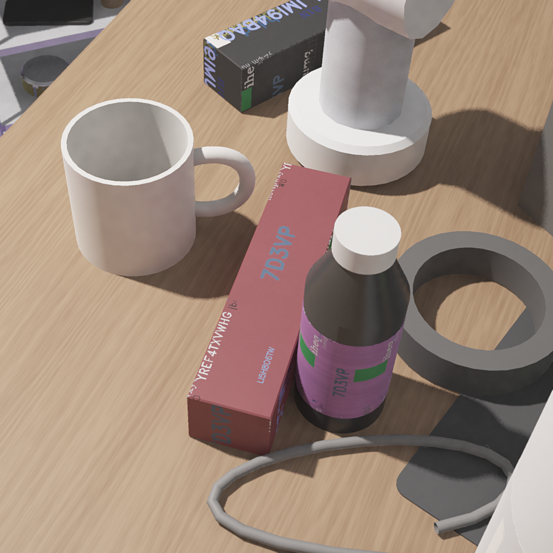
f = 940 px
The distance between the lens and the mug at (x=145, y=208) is 0.529 meters.
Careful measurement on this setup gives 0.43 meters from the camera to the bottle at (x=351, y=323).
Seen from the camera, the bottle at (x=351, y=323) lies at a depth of 0.43 meters.
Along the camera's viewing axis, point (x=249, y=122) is 0.66 meters out.
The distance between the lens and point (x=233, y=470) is 0.474 meters.
